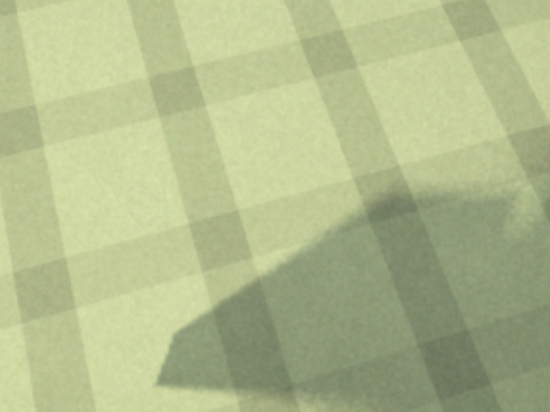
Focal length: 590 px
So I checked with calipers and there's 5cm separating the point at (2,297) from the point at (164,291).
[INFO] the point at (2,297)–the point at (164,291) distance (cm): 5
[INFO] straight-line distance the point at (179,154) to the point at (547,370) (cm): 13
